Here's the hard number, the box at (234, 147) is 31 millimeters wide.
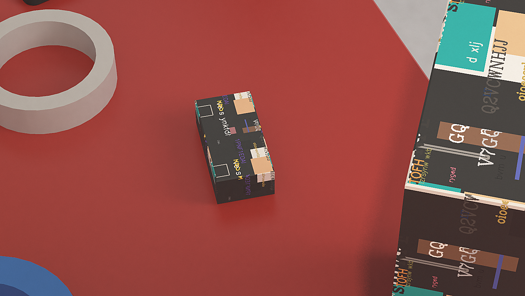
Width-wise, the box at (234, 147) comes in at 31 millimeters.
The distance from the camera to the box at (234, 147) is 633 millimeters.
